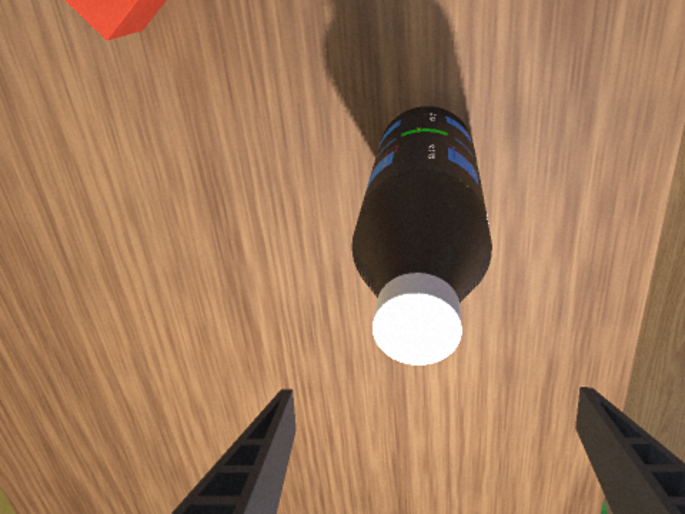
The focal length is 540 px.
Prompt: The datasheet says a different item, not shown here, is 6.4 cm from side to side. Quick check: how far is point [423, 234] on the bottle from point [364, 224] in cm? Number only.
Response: 3

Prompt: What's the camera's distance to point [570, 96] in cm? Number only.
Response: 30.8

